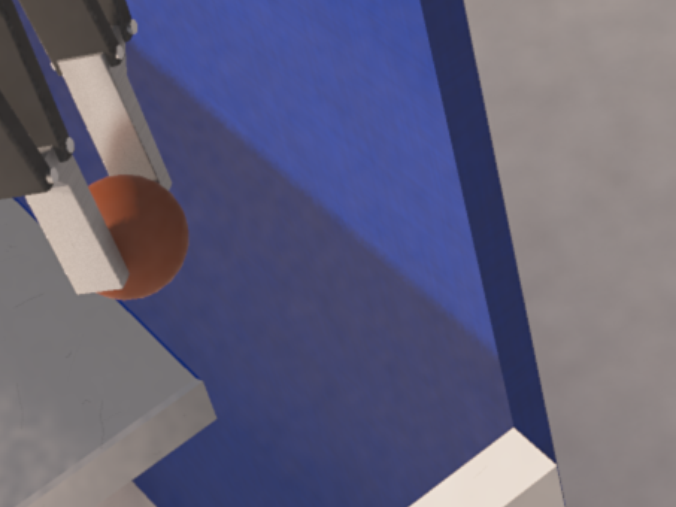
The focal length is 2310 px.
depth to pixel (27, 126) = 0.676 meters.
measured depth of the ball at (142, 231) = 0.713 meters.
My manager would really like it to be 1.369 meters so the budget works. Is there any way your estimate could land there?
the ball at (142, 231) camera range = 0.713 meters.
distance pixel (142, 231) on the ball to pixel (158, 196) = 0.015 meters.
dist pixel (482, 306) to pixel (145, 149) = 0.347 meters.
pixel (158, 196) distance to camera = 0.721 meters.
